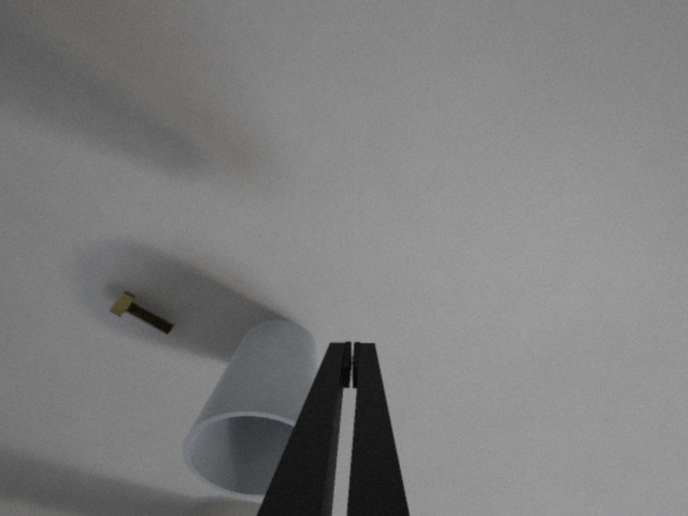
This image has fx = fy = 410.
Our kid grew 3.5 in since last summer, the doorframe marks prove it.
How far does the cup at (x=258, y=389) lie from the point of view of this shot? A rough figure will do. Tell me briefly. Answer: Maybe 8 in.
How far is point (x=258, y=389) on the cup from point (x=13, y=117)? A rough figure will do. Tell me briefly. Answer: It comes to 7 in.
